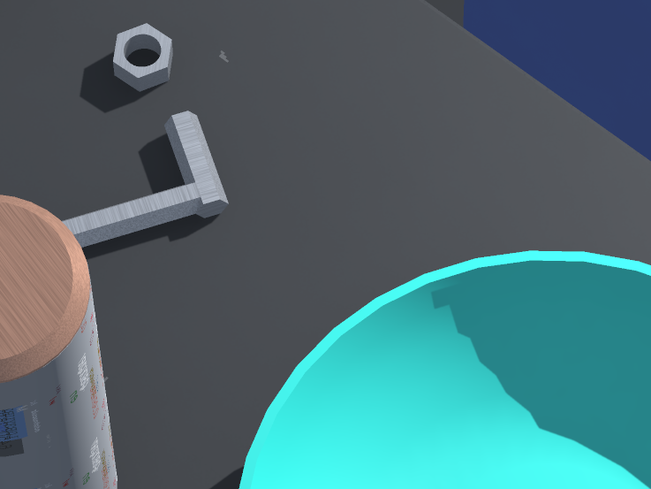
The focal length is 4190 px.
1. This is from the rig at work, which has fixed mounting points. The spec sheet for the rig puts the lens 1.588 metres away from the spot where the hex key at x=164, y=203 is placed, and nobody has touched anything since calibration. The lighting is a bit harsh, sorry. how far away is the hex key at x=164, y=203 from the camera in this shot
1.588 metres
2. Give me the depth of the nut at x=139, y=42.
1.627 metres
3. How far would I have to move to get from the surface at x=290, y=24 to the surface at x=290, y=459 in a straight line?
0.203 metres
